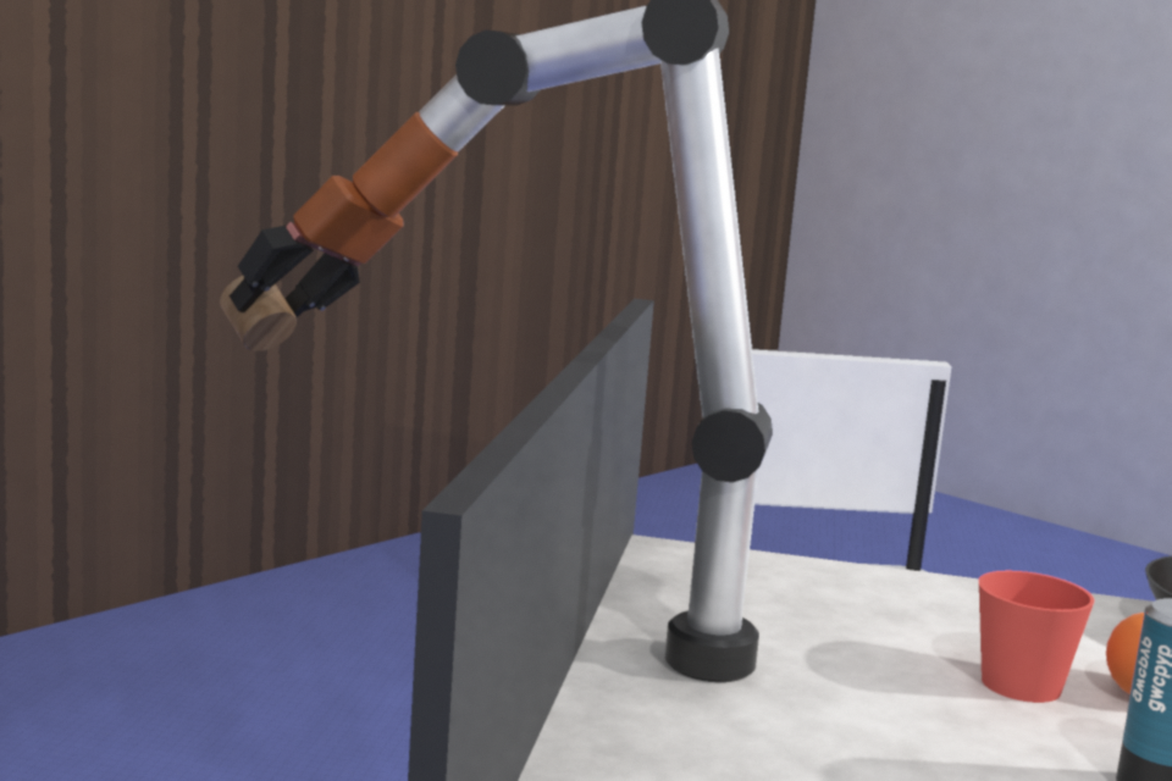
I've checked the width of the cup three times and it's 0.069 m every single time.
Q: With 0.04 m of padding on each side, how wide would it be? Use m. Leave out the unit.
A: 0.149
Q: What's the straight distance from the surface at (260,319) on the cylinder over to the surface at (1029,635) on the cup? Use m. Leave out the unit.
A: 0.589
